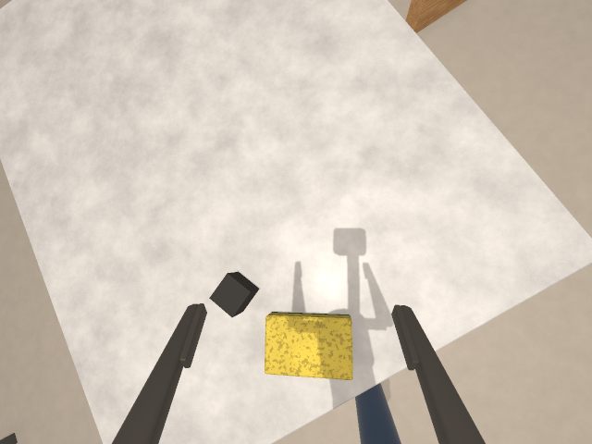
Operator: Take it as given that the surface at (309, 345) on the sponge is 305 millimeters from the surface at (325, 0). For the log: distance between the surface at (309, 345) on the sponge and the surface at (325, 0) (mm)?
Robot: 305 millimeters.
